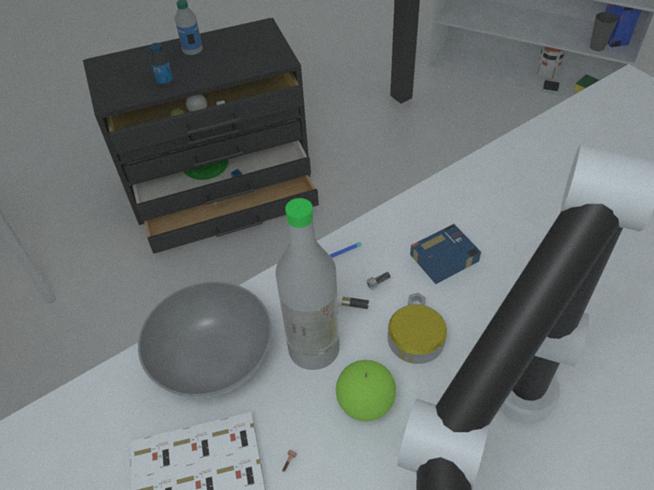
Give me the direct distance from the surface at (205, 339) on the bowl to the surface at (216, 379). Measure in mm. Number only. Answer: 70
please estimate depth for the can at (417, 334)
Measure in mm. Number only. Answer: 915
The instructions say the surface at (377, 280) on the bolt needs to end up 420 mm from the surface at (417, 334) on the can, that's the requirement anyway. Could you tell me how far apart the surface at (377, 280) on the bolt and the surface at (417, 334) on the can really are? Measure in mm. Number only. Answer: 126
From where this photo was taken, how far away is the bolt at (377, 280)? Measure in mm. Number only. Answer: 1006
